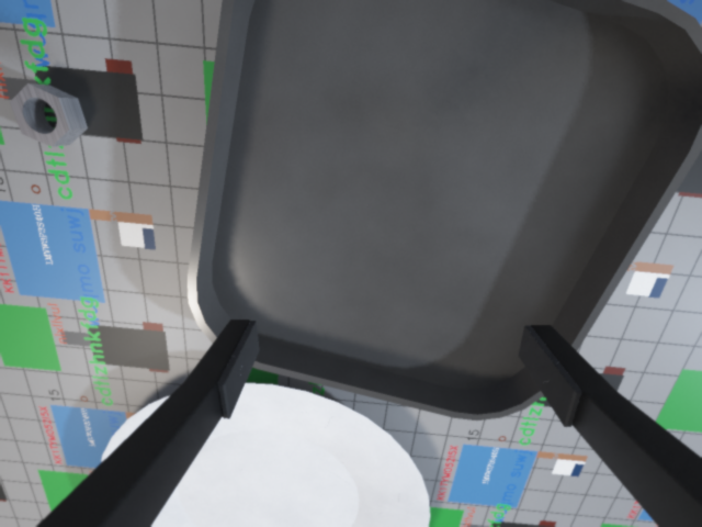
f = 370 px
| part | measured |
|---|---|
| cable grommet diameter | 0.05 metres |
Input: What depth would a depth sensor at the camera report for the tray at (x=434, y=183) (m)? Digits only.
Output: 0.203
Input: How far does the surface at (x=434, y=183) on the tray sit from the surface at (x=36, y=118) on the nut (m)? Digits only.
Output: 0.212
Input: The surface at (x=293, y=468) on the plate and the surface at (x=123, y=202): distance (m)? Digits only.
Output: 0.223
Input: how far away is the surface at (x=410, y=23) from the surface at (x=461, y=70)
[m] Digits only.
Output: 0.032
